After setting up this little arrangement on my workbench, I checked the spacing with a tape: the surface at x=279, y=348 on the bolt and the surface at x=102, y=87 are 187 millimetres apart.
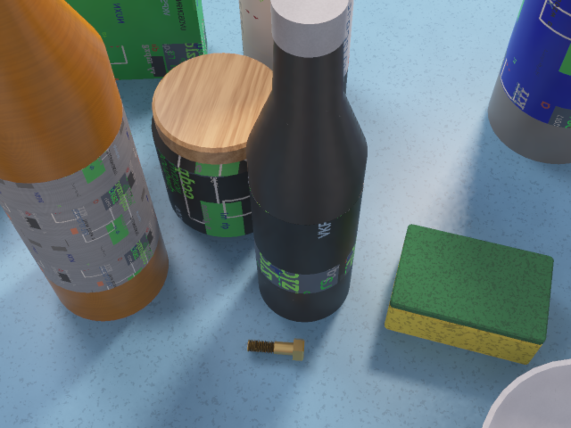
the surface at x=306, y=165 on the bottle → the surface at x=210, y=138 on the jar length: 100 millimetres
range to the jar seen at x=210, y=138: 395 millimetres
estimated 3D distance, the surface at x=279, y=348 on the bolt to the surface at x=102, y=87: 187 millimetres
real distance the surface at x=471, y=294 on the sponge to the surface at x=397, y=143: 145 millimetres
